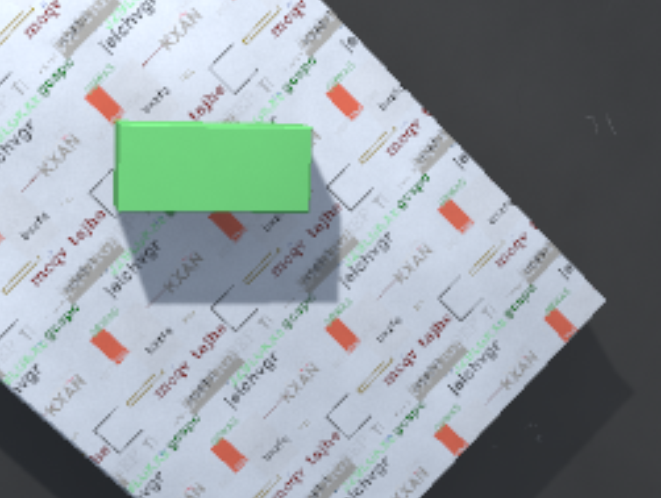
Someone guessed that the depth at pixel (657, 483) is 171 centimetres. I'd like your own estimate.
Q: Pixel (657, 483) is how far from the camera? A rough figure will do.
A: approx. 46 centimetres
